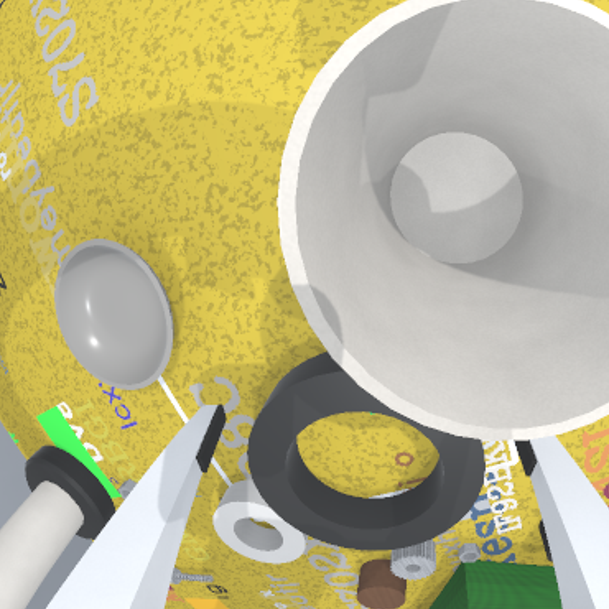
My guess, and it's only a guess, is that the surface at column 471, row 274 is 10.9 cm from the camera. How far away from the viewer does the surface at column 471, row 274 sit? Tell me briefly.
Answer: The camera is 13.9 cm from the surface at column 471, row 274.
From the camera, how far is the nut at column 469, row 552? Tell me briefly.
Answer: Close to 19.4 cm.
